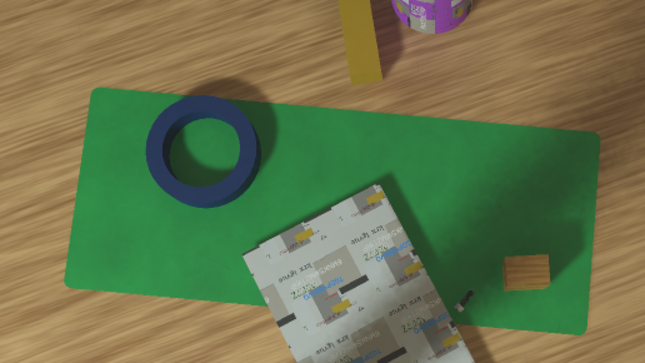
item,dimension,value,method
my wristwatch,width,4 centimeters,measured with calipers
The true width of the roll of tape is 11.4 centimeters.
